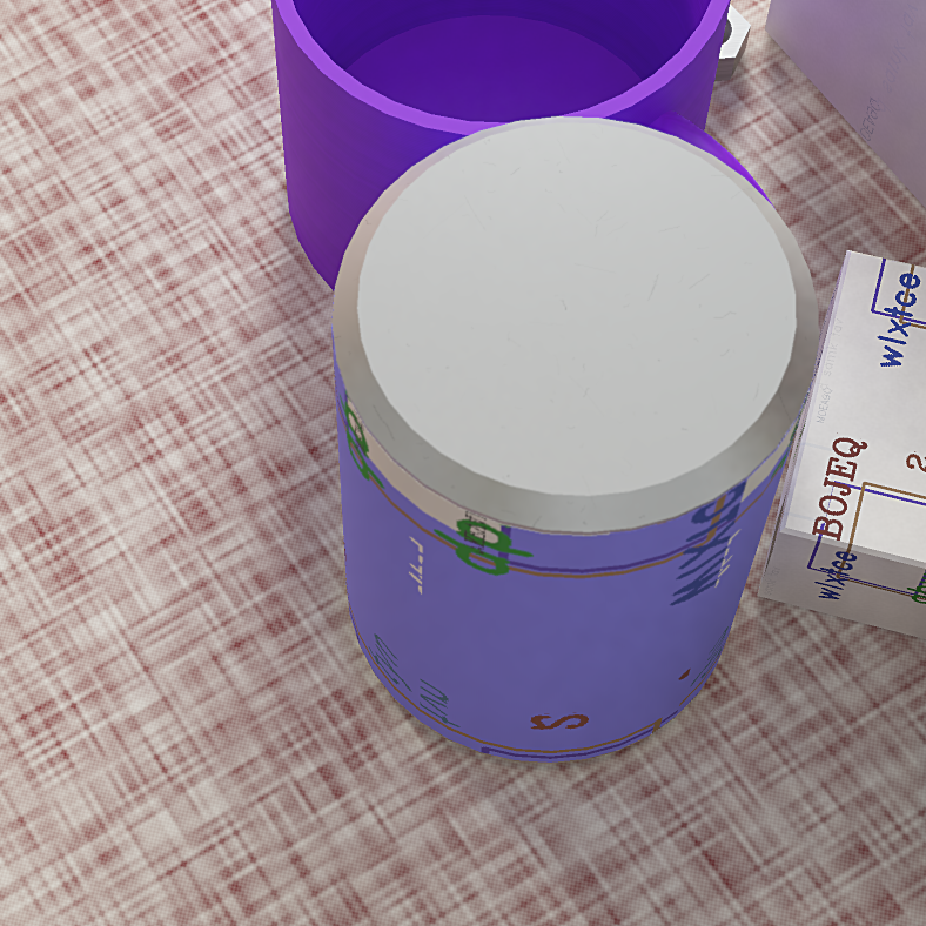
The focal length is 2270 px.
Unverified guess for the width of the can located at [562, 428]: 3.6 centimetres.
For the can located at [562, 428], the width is 7.3 centimetres.
